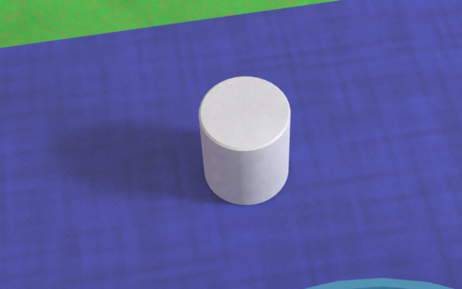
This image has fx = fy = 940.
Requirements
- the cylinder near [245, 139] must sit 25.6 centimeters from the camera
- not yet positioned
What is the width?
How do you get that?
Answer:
Depth ~ 34.9 cm
Opposite edges: (201, 139), (289, 141)
Size in pixels = sqrt((289 - 201)**2 + (141 - 139)**2) = 88 px
True size = depth * size in pixels / focal length = 34.9 * 88 / 940 = 3.3 cm
